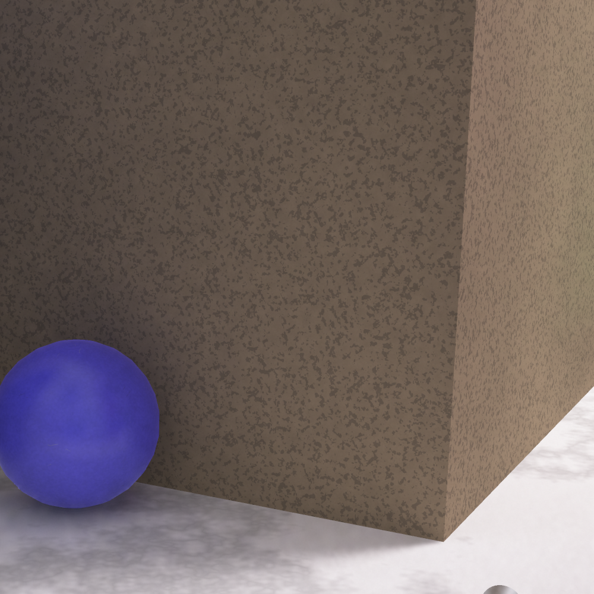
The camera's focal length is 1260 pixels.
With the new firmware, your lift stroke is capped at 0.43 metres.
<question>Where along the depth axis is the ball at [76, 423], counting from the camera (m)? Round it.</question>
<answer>around 0.3 metres</answer>
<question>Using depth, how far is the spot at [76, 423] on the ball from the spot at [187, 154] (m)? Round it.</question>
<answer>around 0.07 metres</answer>
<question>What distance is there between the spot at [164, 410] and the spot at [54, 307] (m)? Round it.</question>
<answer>around 0.04 metres</answer>
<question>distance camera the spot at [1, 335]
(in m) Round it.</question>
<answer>around 0.36 metres</answer>
